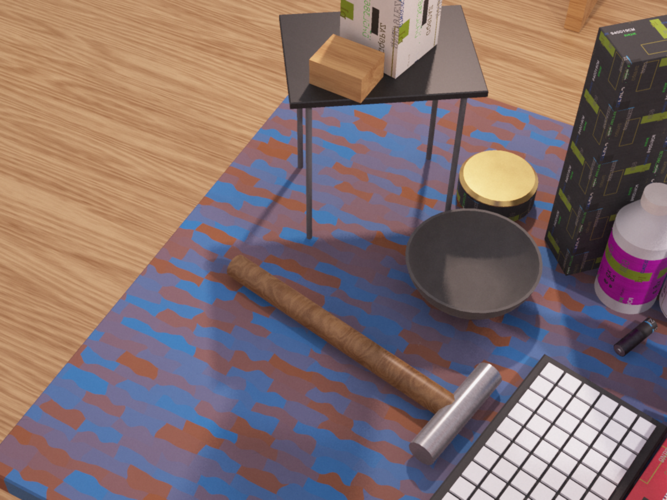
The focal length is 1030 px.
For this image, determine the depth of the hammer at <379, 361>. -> 95.7 cm
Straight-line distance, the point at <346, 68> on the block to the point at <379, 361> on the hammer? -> 27.2 cm
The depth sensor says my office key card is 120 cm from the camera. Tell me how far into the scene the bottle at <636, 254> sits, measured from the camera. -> 96.4 cm
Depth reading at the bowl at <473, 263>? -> 106.2 cm
